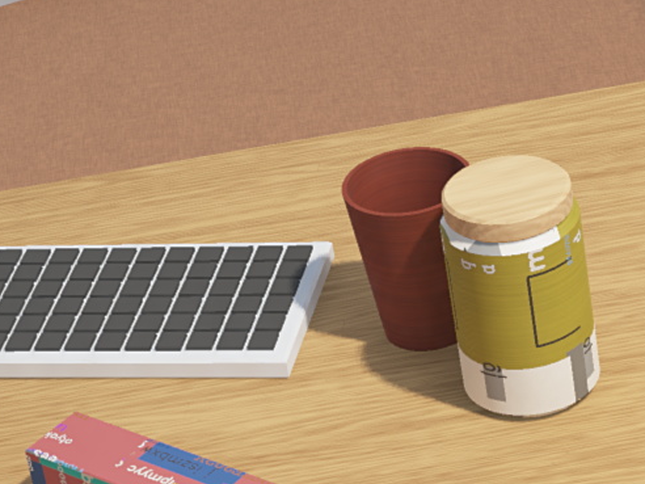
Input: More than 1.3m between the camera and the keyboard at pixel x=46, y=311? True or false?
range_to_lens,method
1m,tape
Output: False.
